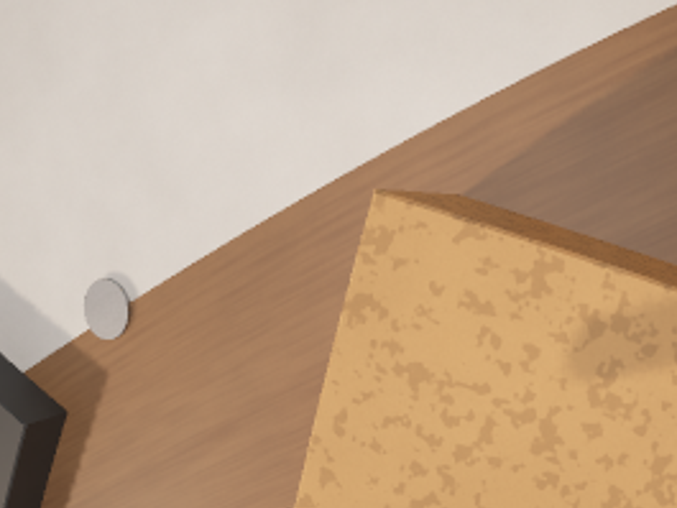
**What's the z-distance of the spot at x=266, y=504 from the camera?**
26.5 centimetres.

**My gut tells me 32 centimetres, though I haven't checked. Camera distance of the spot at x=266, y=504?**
26.5 centimetres.

